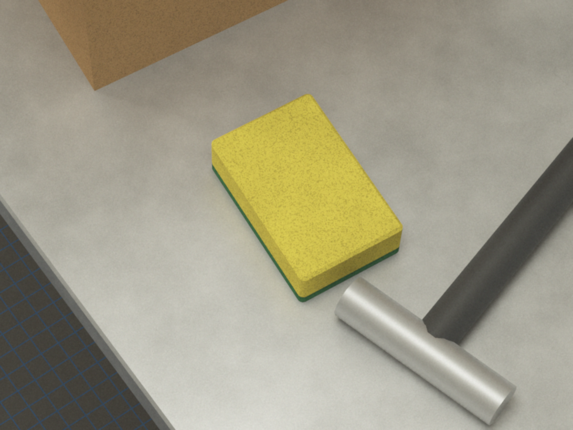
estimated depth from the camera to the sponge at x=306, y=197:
108.8 centimeters
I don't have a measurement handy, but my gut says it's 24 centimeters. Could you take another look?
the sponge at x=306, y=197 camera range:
108.8 centimeters
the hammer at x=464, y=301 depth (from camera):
106.7 centimeters
